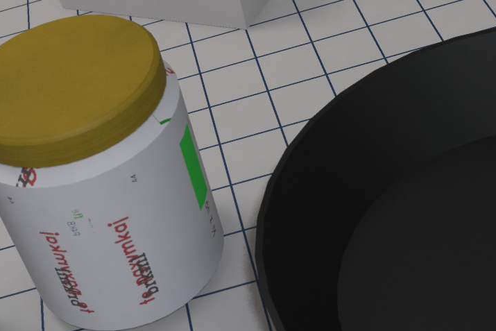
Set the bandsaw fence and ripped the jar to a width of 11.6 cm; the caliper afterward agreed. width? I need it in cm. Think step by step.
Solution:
Real size = 11.6 cm (given)
No estimate is needed, so the answer is 11.6 cm.
